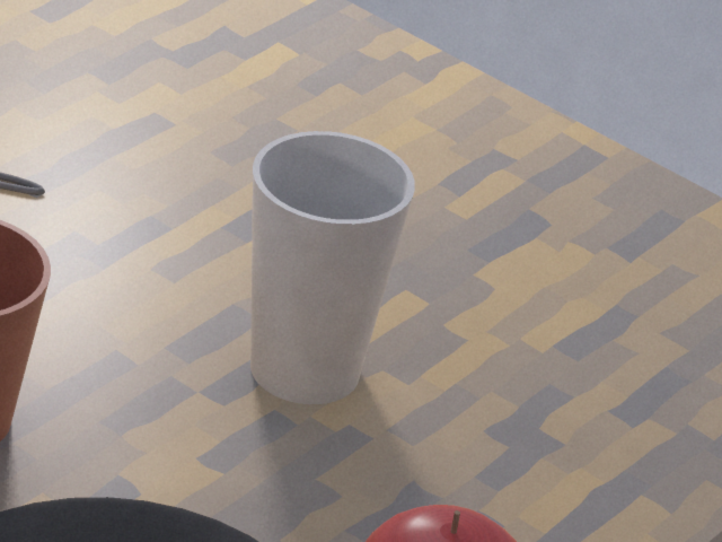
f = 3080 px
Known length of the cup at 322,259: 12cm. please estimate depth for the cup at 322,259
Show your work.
Real size = 12.0 cm (your figure)
Opposite edges: (329, 403), (334, 132)
Size in the image = √((334 − 329)² + (403 − 132)²) = 271 px
Distance from the camera = focal length × real size ÷ size in the image = 3080 × 12.0 ÷ 271 = 136.4 cm
